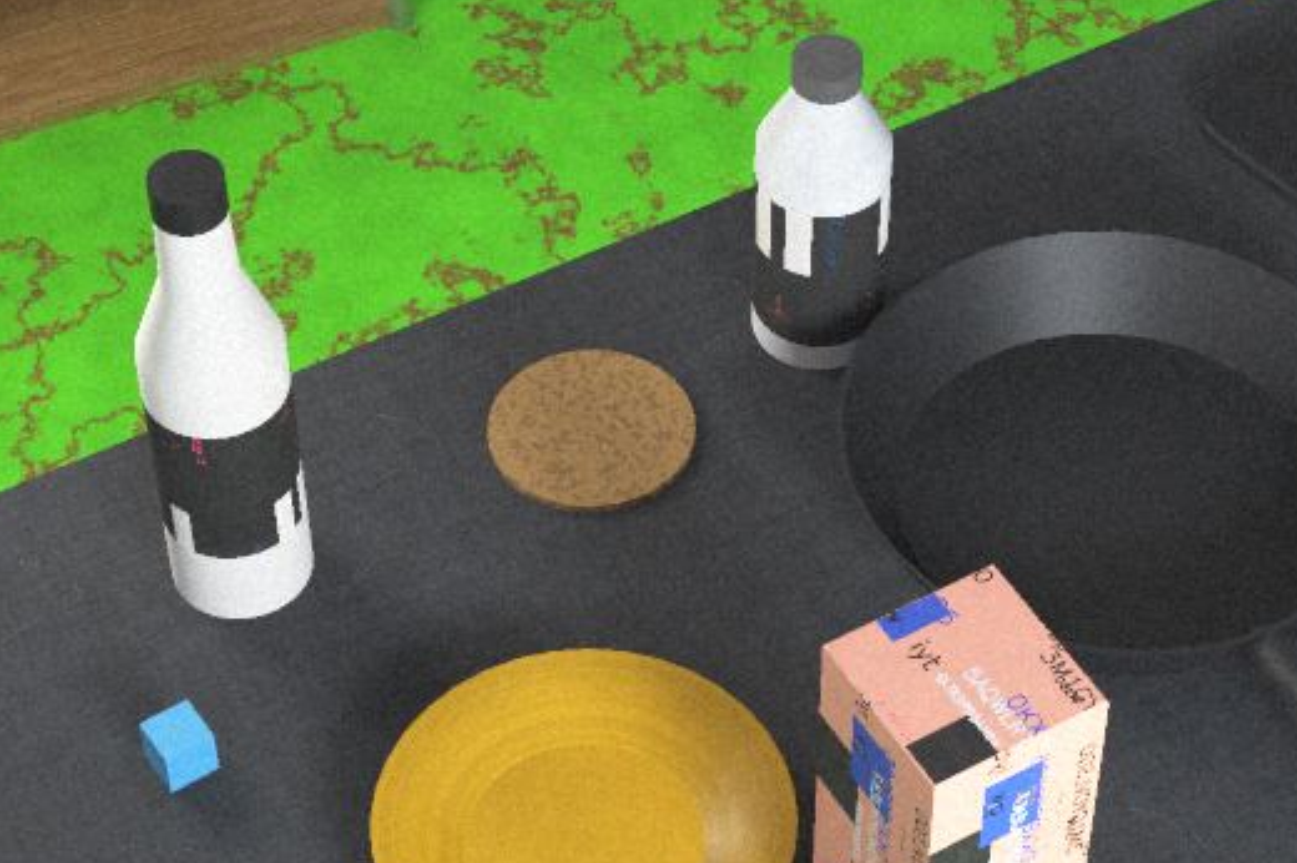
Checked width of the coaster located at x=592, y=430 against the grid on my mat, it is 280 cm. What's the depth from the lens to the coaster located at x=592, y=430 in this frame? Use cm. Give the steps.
280 cm can't be right, so I'll go by the picture.
Real size ≈ 9.1 cm
Edges: (487, 430), (694, 430)
Apparent size = 694 - 487 = 207 px
Focal length ≈ 3570 px
Distance from the camera = focal length * real size / apparent size = 3570 * 9.1 / 207 = 156.9 cm
